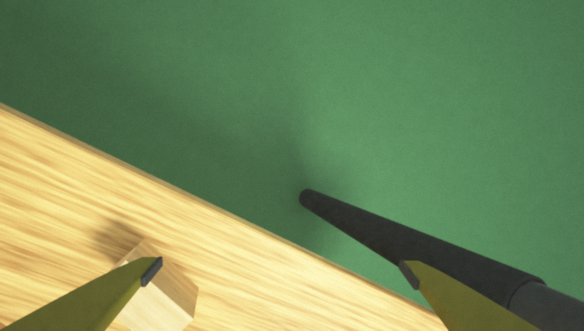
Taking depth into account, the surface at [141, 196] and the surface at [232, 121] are 91.4cm apart.
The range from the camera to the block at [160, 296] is 19.6cm.
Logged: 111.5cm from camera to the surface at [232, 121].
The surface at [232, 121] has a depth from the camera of 111.5cm.
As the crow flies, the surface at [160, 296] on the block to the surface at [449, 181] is 156.3cm.
